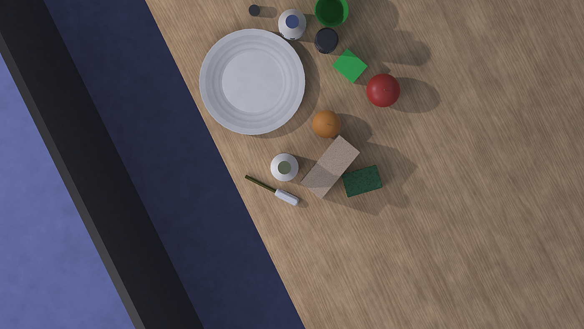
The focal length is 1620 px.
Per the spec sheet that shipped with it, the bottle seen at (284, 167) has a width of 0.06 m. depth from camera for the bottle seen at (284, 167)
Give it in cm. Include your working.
Real size = 6.0 cm (your figure)
Opposite edges: (270, 167), (298, 167)
Apparent size = 298 - 270 = 28 px
Depth = focal length * real size / apparent size = 1620 * 6.0 / 28 = 347.1 cm
